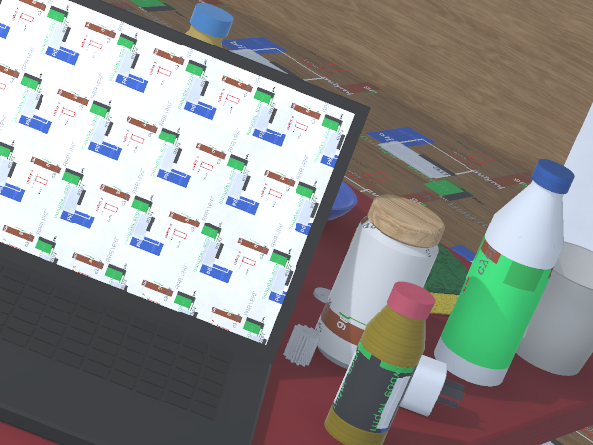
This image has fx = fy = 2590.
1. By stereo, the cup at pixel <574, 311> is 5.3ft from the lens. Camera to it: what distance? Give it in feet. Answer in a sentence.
It's 5.3ft away.
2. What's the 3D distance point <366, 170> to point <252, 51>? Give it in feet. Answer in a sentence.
It comes to 1.3ft.
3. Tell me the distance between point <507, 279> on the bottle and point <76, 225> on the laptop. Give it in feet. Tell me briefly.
Straight line: 0.9ft.
